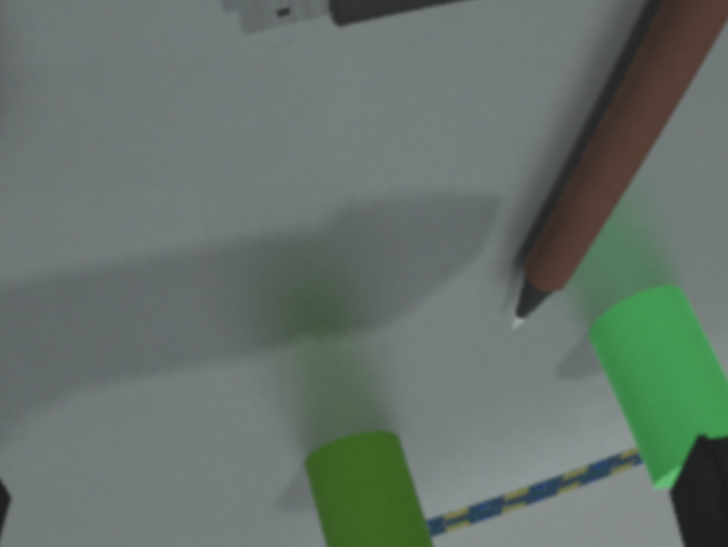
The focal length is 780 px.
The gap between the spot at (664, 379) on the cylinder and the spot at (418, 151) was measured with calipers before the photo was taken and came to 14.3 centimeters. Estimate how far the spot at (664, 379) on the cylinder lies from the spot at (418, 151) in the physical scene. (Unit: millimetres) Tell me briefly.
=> From what you told me, 143 millimetres.
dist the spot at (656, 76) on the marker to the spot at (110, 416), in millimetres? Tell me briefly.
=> It comes to 195 millimetres.
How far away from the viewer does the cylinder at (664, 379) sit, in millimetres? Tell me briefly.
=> It's 263 millimetres away.
